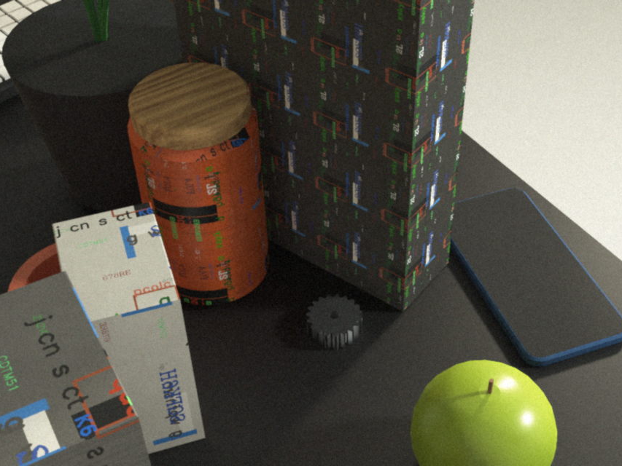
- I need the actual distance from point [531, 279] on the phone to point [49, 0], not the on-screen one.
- 55.2 cm.
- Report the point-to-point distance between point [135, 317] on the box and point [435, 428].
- 16.9 cm.
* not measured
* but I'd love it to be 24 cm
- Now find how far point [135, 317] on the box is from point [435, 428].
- 16.9 cm.
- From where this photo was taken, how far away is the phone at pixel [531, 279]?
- 66.1 cm.
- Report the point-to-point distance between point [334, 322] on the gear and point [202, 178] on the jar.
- 13.3 cm.
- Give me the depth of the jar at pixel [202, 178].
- 57.8 cm.
